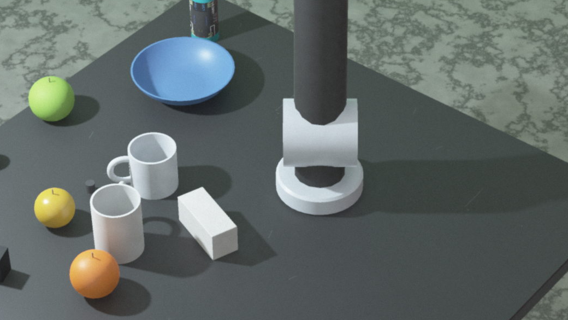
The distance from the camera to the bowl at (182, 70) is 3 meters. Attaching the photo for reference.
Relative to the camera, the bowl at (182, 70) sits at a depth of 3 meters.
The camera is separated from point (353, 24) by 4.28 meters.
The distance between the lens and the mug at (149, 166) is 2.7 meters.
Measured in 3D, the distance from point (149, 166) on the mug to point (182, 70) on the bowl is 0.35 meters.
